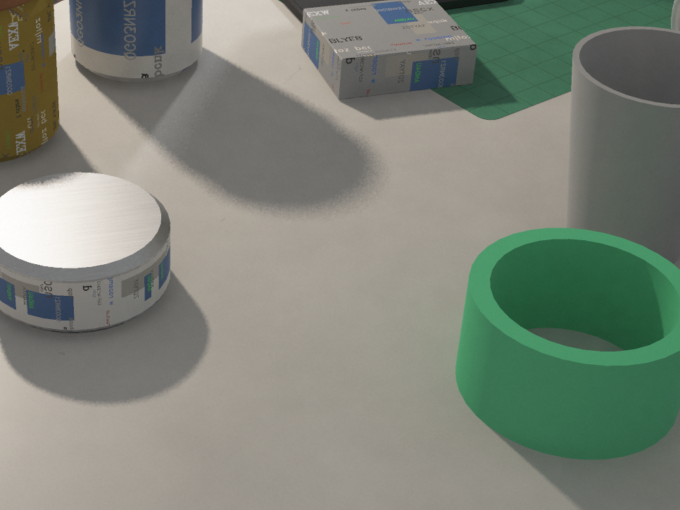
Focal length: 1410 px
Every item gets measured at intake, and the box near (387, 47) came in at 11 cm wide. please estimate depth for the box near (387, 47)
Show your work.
Real size = 11.0 cm (from the question)
Opposite edges: (308, 55), (471, 39)
Apparent size = √((471 − 308)² + (55 − 39)²) = 164 px
Depth = focal length × real size ÷ apparent size = 1410 × 11.0 ÷ 164 = 94.6 cm
